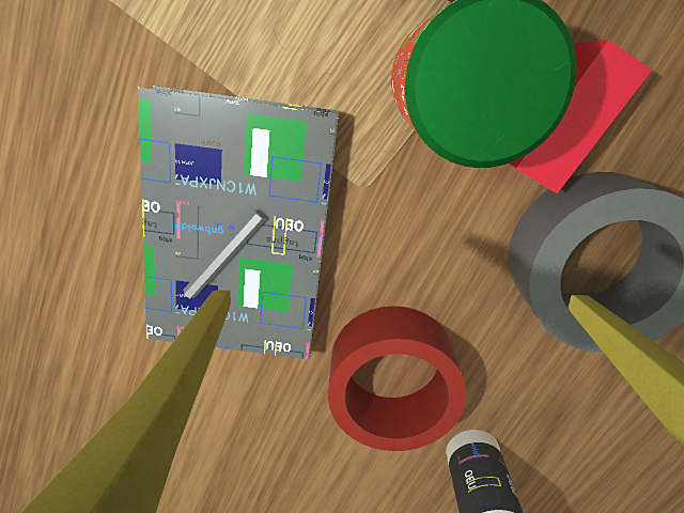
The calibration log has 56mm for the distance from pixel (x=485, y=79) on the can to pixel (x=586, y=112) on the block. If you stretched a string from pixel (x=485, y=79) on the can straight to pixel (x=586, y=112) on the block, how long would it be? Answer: 56mm
